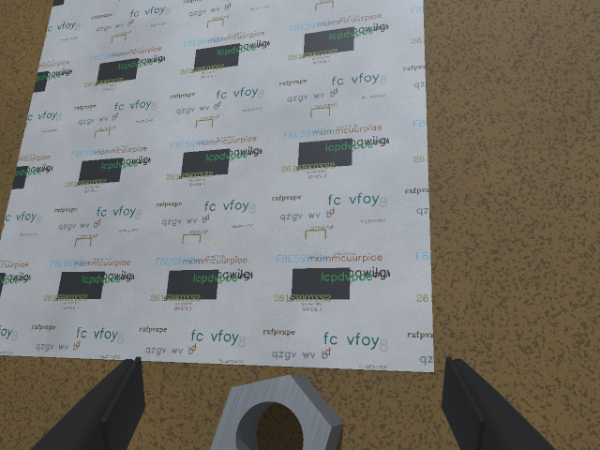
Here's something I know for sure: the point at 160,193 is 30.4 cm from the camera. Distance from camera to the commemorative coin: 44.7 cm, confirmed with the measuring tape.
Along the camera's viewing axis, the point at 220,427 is 22.8 cm out.
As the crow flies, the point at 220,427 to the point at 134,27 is 26.7 cm.
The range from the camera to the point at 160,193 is 30.4 cm.
